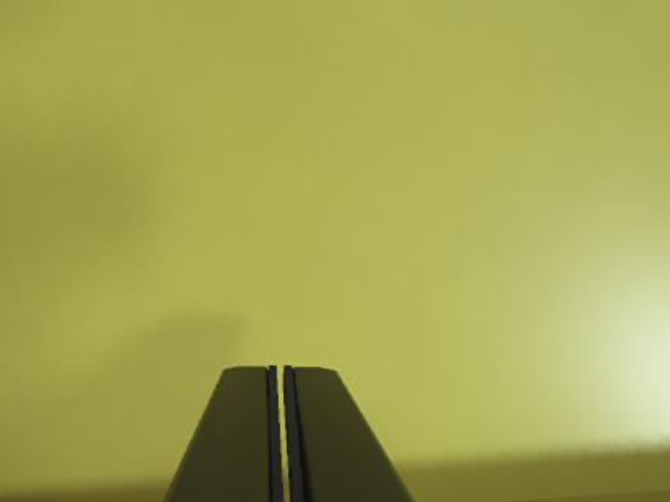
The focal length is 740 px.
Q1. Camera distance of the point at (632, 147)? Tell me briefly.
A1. Around 18.5 cm.

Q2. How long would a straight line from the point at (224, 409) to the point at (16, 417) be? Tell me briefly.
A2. The distance is about 12.3 cm.

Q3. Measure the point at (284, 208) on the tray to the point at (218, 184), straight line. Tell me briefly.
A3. It's about 1.7 cm.

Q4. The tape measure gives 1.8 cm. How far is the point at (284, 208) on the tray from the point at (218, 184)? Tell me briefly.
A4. I get 1.8 cm.

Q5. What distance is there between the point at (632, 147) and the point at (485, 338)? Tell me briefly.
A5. It comes to 6.2 cm.

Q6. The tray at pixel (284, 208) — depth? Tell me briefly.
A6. The depth is 18.9 cm.

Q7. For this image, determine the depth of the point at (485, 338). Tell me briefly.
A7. The depth is 20.9 cm.

